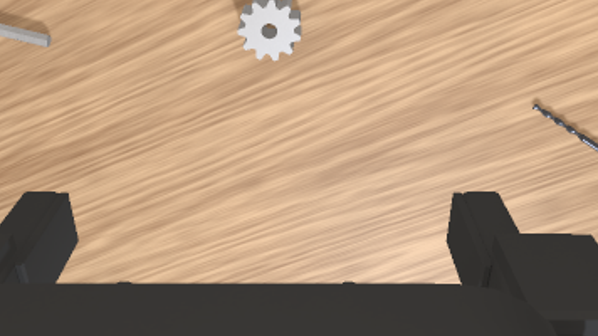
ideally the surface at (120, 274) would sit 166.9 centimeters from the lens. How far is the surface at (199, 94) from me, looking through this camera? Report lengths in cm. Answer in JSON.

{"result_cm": 26.4}

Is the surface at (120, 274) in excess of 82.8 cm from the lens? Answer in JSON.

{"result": false}

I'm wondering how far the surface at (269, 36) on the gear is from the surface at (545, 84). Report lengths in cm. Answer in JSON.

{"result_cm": 12.4}

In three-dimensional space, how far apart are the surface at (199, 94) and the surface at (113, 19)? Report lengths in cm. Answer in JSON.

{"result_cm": 4.9}

